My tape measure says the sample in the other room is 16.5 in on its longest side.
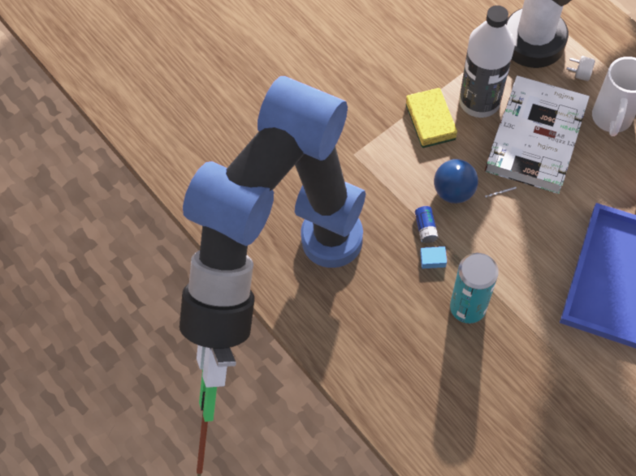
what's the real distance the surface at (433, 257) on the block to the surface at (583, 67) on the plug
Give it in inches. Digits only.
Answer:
16.6
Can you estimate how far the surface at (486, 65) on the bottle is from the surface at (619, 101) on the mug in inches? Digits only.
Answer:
8.4
